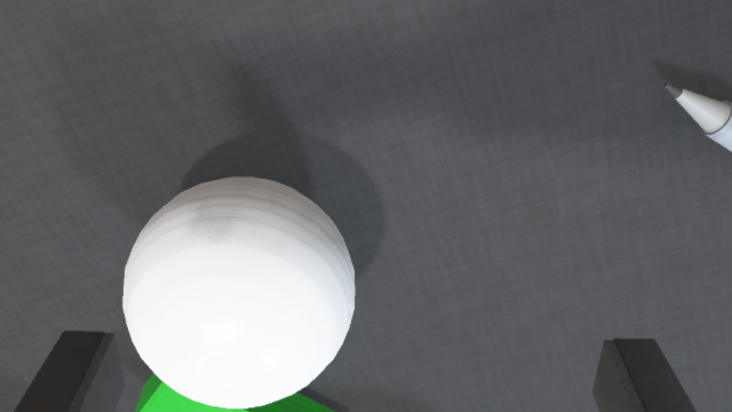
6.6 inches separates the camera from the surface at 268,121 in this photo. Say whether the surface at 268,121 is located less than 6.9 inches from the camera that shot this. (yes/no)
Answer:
yes
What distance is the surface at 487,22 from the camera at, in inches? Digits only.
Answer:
6.1
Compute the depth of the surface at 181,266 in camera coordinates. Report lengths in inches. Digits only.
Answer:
5.5
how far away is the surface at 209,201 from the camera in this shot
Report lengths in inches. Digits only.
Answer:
5.7
